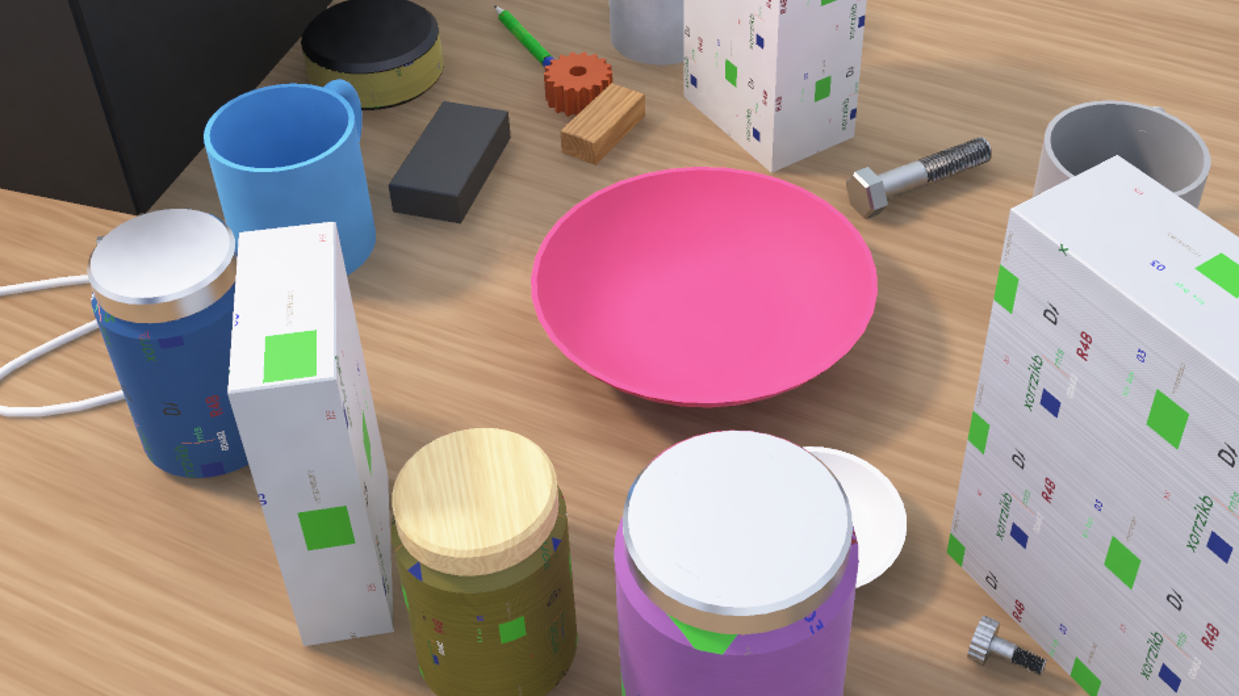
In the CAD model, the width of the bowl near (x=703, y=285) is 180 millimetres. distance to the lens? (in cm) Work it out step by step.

True span ≈ 18.0 cm, as given
Edge pixels: (531, 286), (877, 286)
Span in the image = 877 - 531 = 346 px
Focal length ≈ 1470 px
Depth = focal length · true span / span in the image = 1470 · 18.0 / 346 = 76.5 cm
